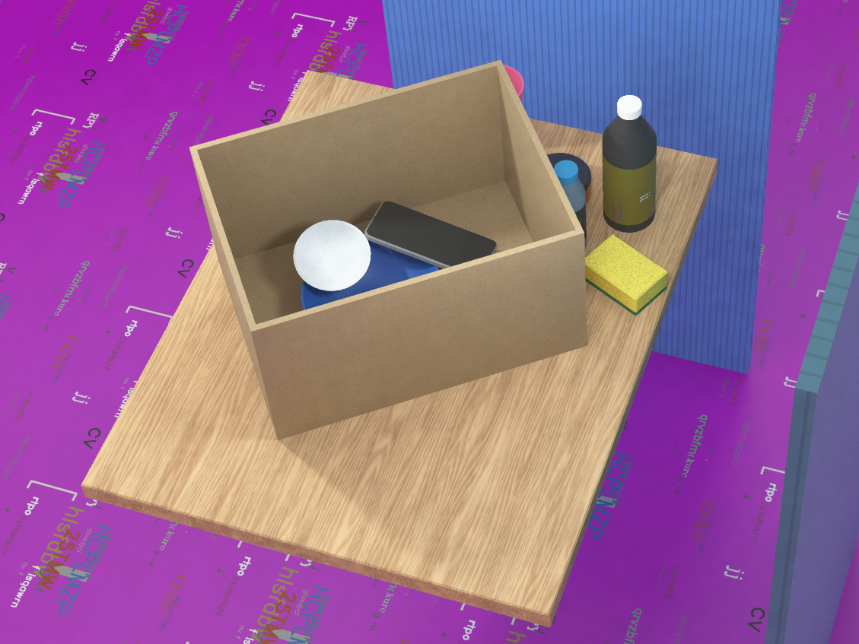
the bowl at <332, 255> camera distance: 2.5 m.
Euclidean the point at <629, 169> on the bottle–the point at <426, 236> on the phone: 0.3 m.
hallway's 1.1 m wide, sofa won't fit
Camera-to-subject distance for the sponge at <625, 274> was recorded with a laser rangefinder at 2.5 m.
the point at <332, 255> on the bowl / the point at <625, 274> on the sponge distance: 0.4 m.
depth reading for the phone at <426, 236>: 2.5 m.
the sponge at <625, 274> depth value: 2.5 m.
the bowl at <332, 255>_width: 0.1 m.
